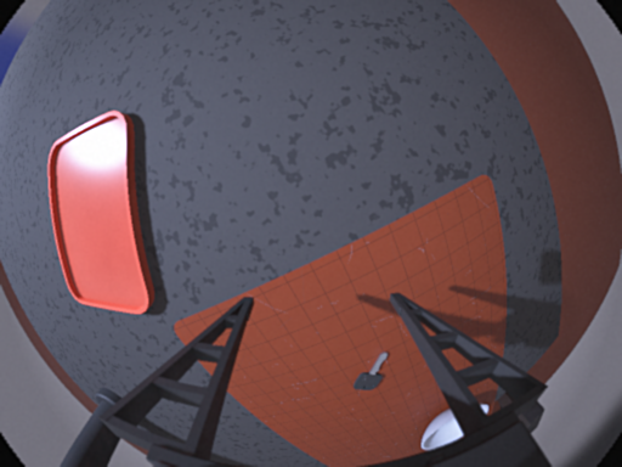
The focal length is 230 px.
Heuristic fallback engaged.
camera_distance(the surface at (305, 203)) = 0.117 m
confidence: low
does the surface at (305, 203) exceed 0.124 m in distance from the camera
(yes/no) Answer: yes
